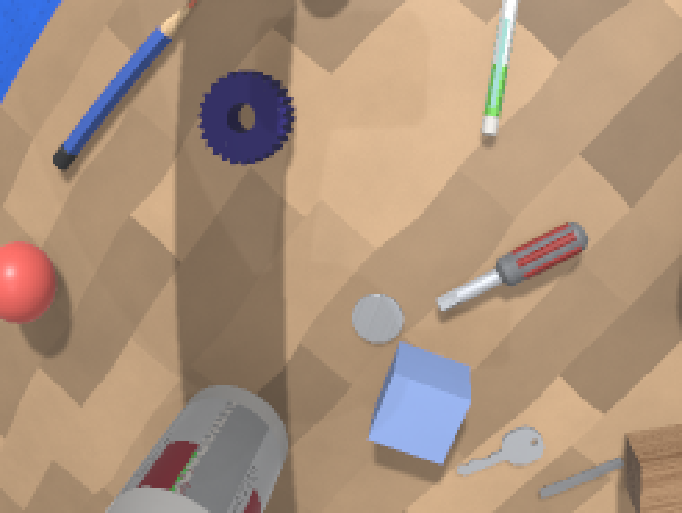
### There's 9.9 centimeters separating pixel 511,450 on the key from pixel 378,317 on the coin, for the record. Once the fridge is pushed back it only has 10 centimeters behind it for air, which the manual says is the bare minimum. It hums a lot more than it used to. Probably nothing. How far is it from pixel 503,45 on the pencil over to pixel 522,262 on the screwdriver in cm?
9.5 centimeters.

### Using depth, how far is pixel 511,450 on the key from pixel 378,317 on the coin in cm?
9.9 centimeters.

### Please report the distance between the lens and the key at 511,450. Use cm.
30.1 centimeters.

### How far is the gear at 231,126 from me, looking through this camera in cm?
27.1 centimeters.

